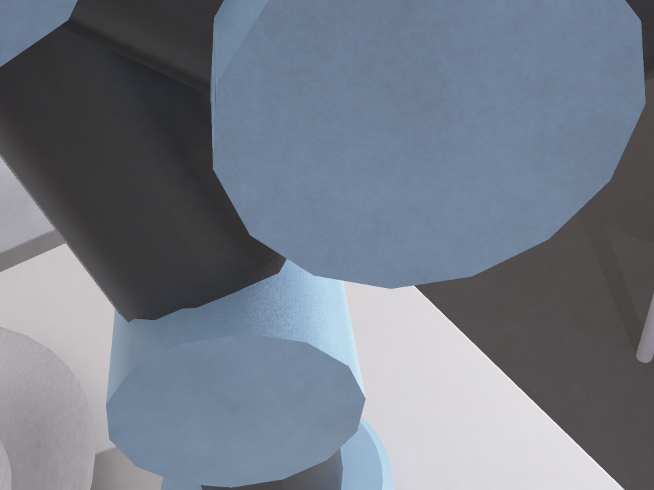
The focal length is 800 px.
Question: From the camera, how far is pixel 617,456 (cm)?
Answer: It's about 131.8 cm away.

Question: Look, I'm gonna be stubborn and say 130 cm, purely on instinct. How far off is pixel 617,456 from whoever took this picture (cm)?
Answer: Maybe 131.8 cm.

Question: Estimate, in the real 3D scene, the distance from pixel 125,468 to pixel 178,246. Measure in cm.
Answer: ~22 cm

